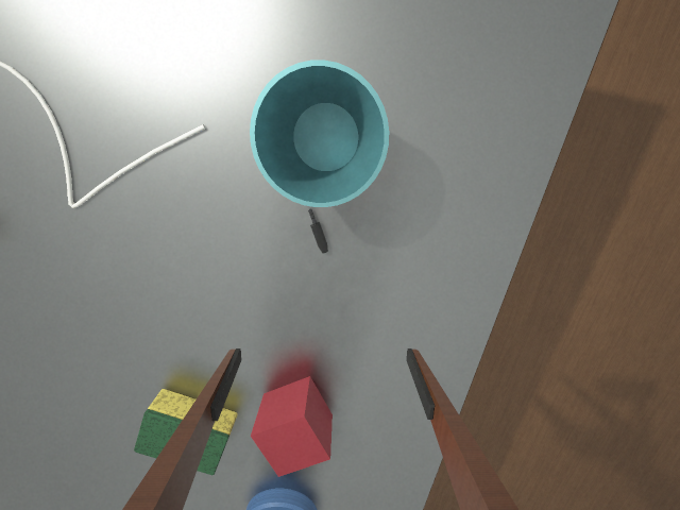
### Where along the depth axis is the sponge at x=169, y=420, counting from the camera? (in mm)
about 341 mm

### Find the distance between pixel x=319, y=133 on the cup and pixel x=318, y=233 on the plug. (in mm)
about 84 mm

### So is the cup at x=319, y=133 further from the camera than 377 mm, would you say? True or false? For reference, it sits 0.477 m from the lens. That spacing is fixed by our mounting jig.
true

